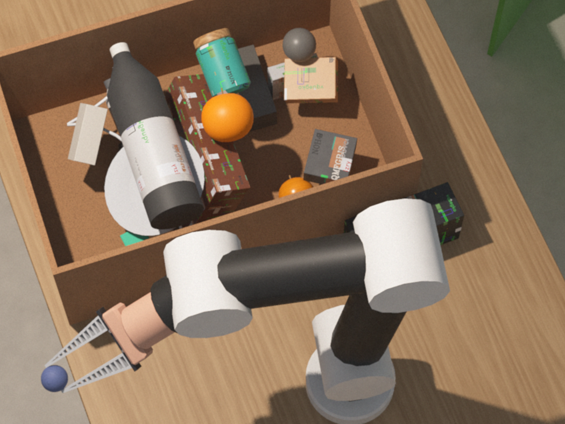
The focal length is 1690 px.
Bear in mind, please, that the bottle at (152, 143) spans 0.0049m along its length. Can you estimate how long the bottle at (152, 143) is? About 0.32m, going by the photo. Is 0.0049m a typo?
